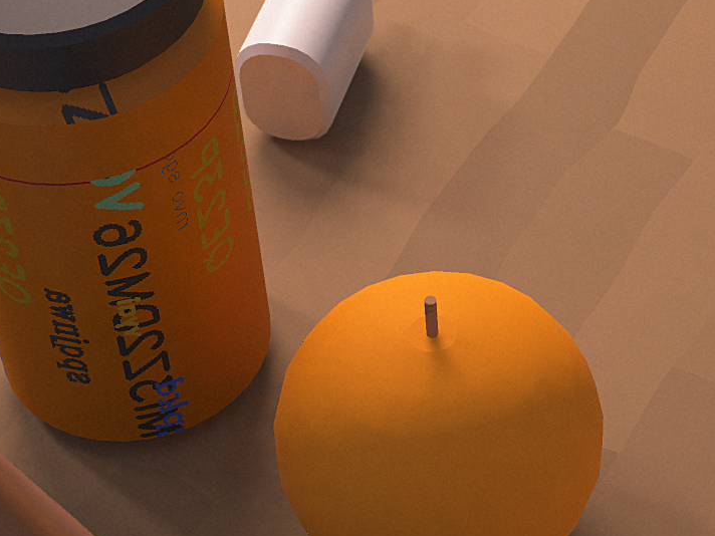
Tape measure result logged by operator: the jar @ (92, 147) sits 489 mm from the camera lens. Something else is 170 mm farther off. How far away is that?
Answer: 659 mm
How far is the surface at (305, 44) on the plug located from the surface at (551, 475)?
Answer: about 188 mm
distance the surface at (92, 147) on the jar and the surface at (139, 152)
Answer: about 12 mm
